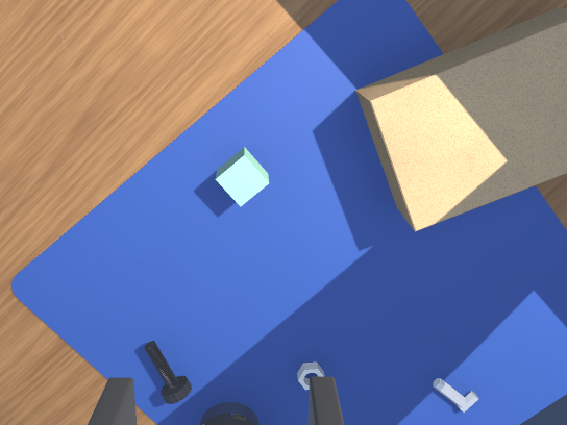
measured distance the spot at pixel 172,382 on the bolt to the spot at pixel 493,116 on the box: 31 cm
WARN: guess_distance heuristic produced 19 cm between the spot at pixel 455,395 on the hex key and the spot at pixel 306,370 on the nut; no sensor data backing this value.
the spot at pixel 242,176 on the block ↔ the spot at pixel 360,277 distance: 13.1 cm
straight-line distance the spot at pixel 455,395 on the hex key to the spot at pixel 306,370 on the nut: 12.9 cm
